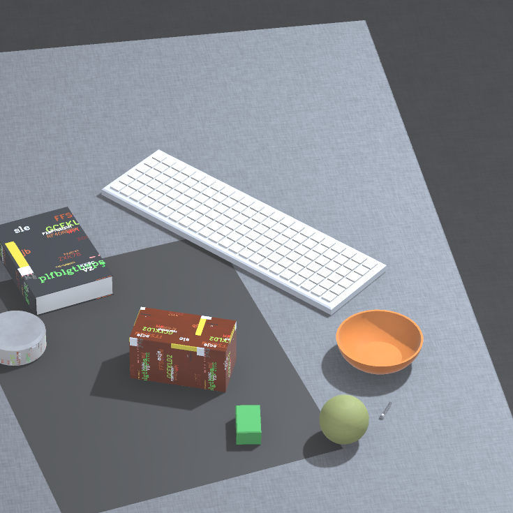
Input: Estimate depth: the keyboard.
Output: 3.89 metres, roughly.
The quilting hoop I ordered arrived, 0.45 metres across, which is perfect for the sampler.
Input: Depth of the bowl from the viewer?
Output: Roughly 3.73 metres.
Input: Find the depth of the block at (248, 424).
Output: 3.57 metres from the camera.
